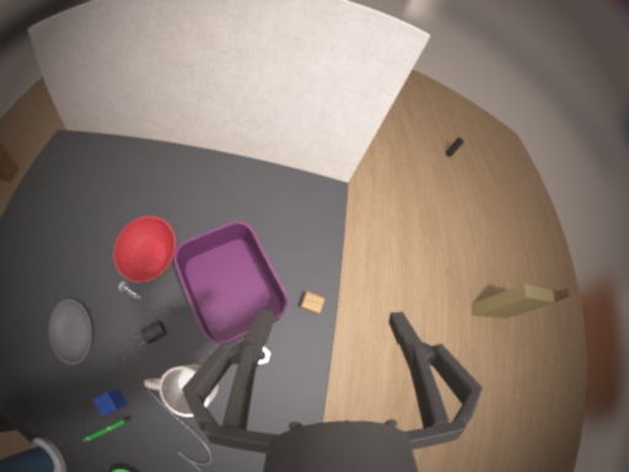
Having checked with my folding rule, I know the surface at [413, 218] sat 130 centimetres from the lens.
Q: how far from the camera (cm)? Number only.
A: 130
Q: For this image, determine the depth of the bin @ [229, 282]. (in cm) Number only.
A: 30.5
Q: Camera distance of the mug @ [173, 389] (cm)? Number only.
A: 20.7
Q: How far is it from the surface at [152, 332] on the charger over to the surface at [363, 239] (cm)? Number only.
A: 101.5
